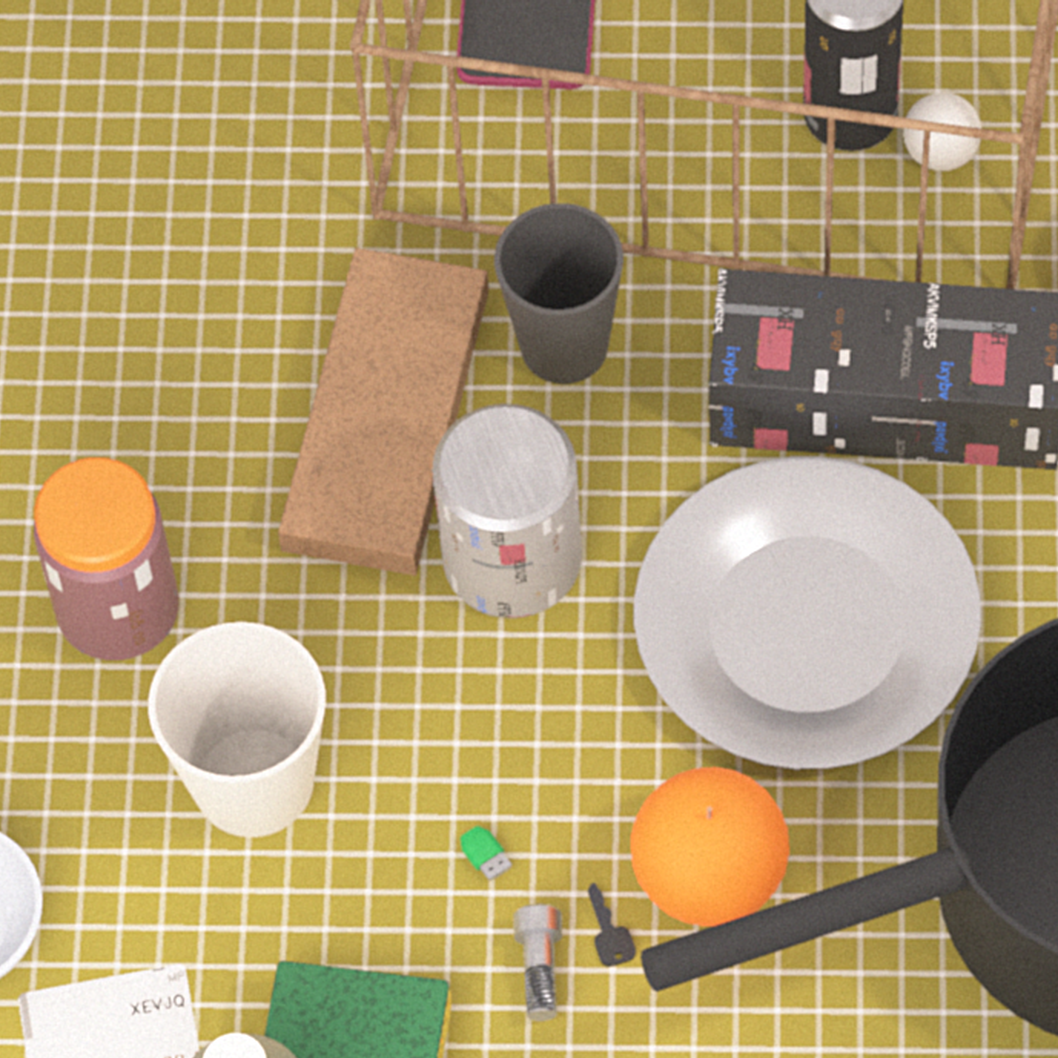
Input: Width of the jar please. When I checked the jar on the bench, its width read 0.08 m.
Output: 0.08 m
